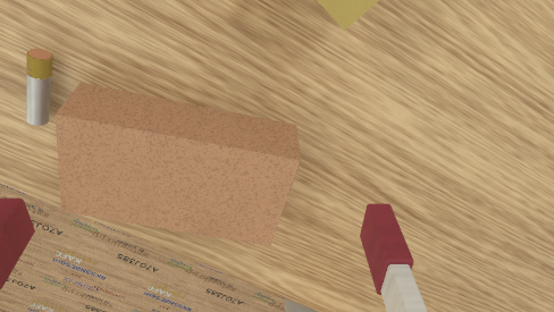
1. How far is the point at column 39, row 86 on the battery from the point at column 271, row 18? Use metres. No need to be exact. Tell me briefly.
Roughly 0.15 m in a straight line.
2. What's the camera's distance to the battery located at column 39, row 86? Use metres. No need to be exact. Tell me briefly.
Roughly 0.25 m from the viewpoint.
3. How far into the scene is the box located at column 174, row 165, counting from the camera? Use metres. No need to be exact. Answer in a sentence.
It's about 0.26 m away.
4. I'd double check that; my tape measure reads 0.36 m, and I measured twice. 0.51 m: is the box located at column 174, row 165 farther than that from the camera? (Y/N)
N.
